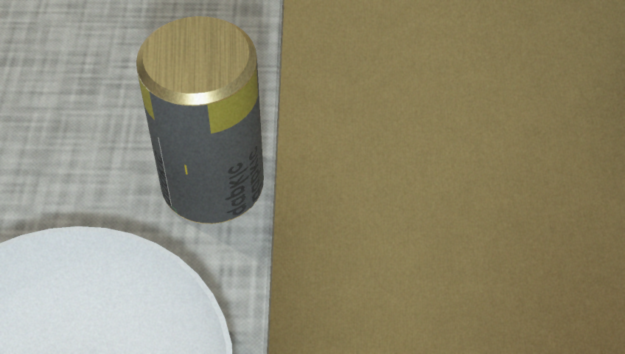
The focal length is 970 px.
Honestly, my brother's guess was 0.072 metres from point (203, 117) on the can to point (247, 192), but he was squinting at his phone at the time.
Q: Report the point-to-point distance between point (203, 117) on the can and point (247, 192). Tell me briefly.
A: The Euclidean distance from point (203, 117) on the can to point (247, 192) measures 0.086 metres.
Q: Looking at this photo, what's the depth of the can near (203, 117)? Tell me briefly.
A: Seen from the camera, the can near (203, 117) lies at a depth of 0.521 metres.
